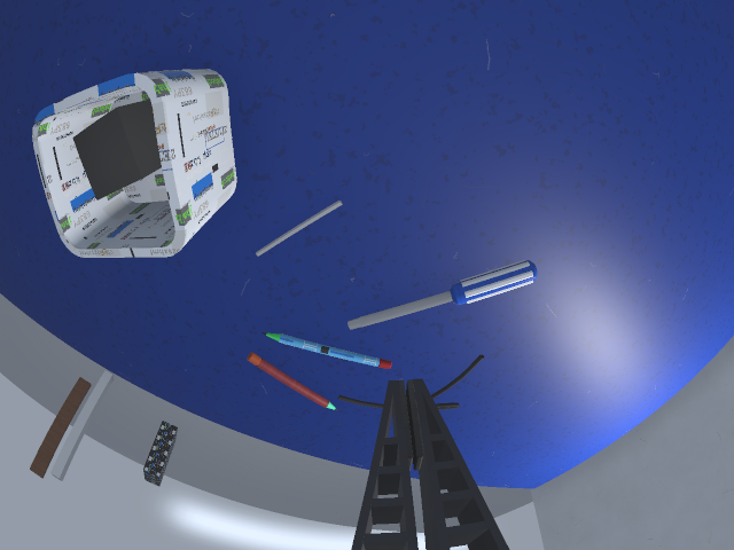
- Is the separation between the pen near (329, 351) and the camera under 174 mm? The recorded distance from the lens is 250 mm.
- no
